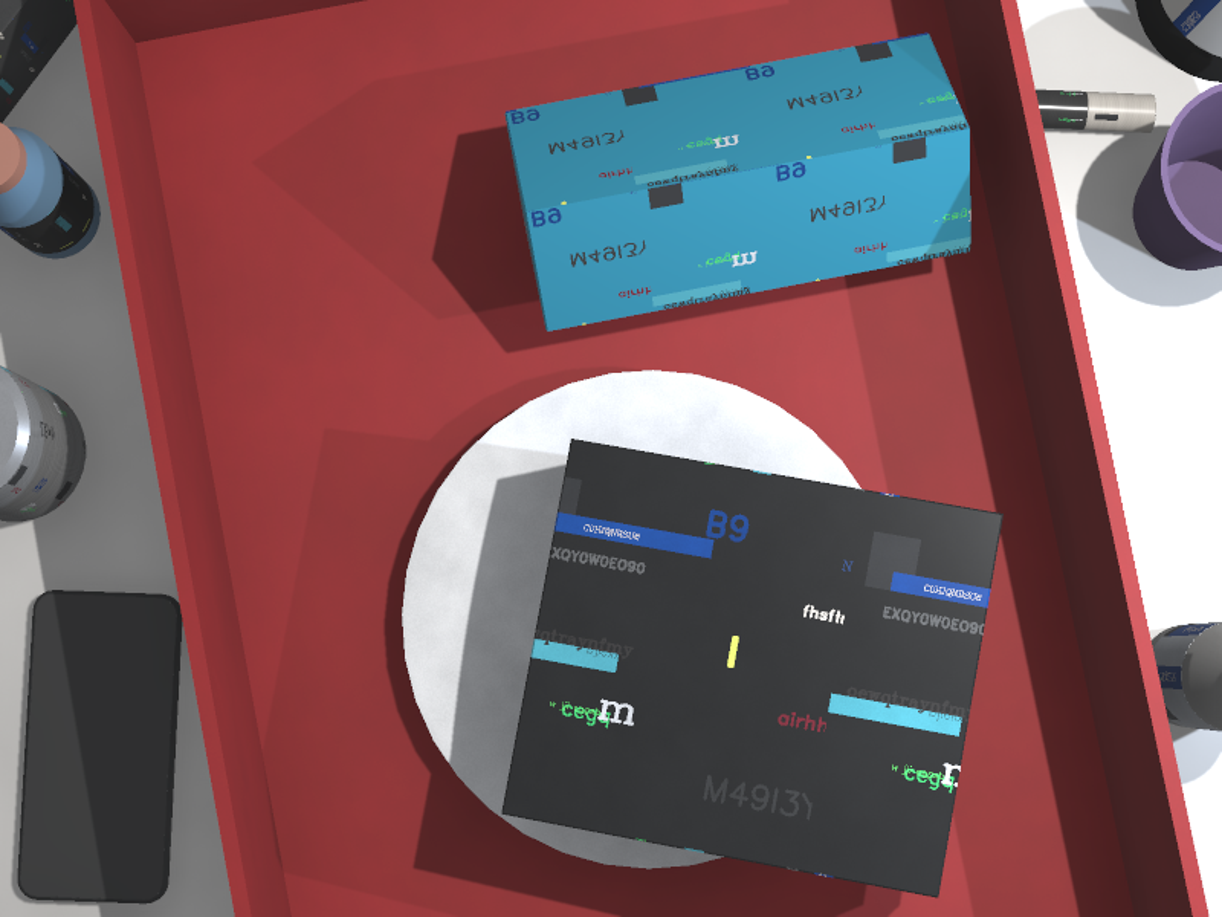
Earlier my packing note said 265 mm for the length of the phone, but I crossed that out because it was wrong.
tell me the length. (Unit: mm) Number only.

143

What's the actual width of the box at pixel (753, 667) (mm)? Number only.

188

